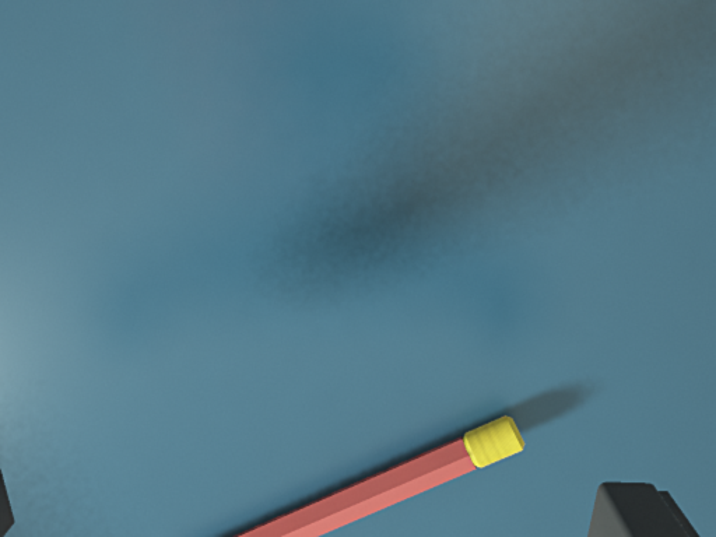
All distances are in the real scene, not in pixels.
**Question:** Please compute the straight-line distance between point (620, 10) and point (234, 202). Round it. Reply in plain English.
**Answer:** The segment joining point (620, 10) and point (234, 202) has a length of 8 cm.

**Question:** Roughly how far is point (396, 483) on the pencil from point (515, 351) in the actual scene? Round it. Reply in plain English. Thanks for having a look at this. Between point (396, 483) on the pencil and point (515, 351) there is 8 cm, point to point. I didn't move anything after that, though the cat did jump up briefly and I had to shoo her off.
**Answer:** Point (396, 483) on the pencil and point (515, 351) are 8 cm apart.

